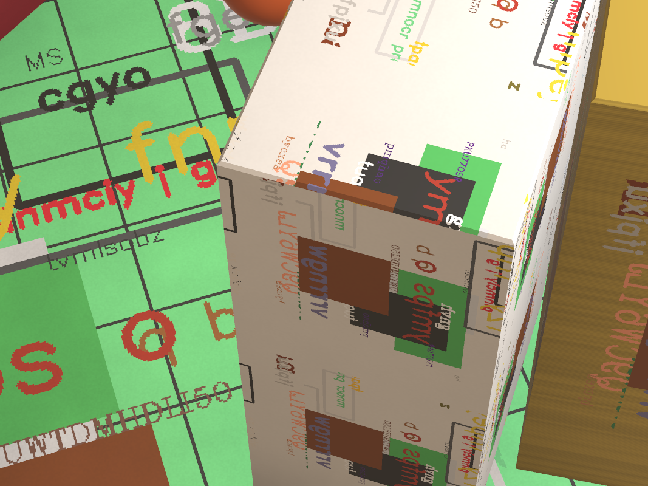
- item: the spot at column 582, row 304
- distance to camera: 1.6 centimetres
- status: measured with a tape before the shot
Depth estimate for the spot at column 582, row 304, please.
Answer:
That 1.6 centimetres doesn't fit this picture. I'd estimate 40.8 centimetres.
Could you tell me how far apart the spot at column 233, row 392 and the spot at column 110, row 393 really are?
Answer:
3.9 centimetres
